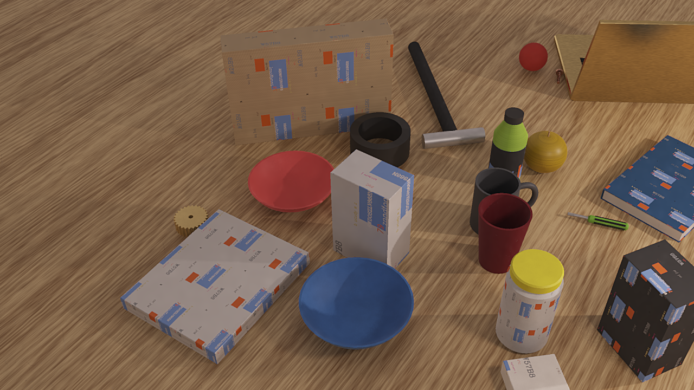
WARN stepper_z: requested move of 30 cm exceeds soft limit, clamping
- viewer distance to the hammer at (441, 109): 136.5 cm
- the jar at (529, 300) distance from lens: 91.9 cm
